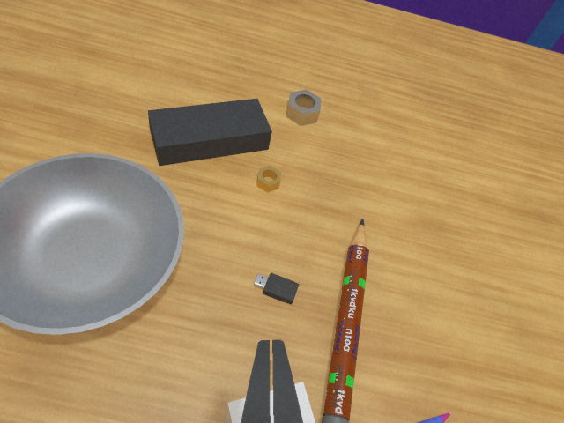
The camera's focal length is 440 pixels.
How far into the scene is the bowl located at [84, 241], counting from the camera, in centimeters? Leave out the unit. 26.7
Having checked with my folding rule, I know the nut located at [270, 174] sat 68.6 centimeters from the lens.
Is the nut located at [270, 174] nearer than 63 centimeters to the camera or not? no
